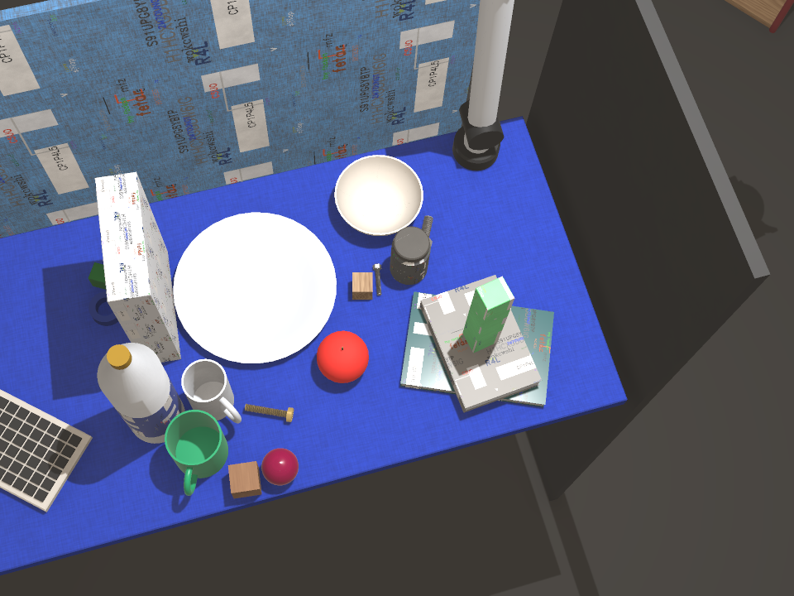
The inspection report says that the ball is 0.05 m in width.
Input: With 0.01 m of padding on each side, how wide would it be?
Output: 0.07 m
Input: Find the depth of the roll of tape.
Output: 1.61 m
